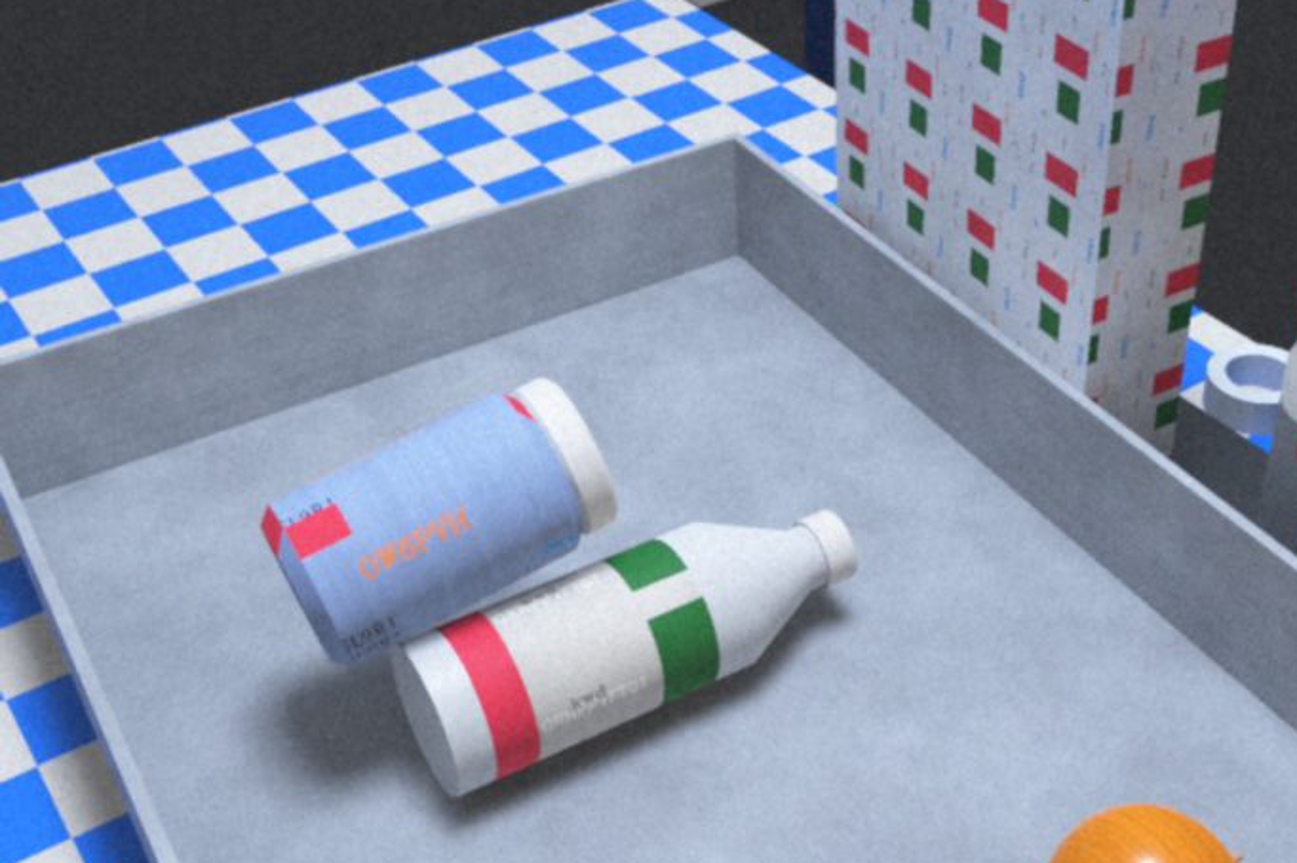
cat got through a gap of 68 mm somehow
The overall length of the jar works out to 119 mm.
